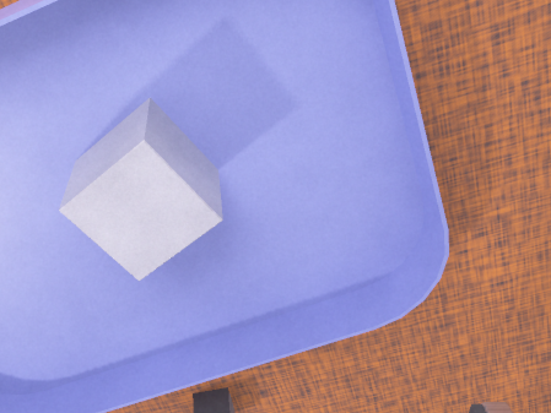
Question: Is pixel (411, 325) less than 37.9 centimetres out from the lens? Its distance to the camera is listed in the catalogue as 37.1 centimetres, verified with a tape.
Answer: Yes

